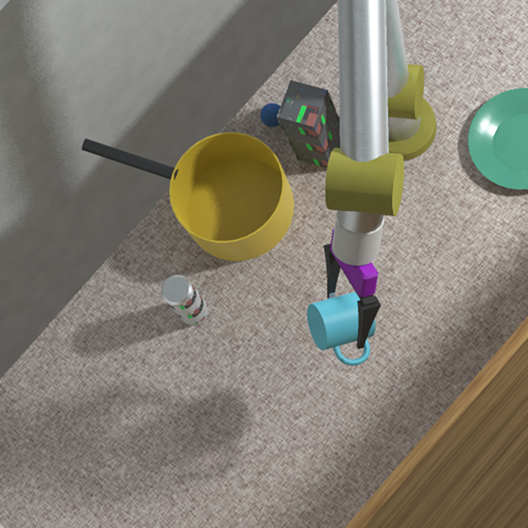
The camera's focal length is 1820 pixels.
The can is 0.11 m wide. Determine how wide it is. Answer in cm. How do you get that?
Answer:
Real size = 11.0 cm (your figure)
There's nothing to calculate: the width is 11.0 cm.
